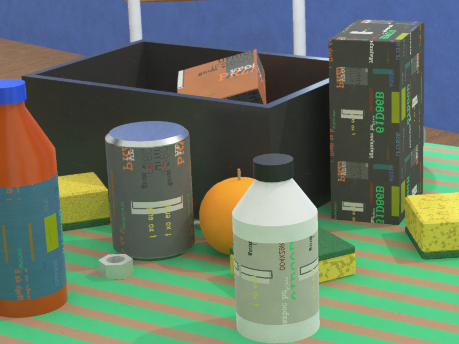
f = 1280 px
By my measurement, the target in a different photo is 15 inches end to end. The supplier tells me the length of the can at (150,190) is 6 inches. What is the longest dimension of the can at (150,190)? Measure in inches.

6 inches

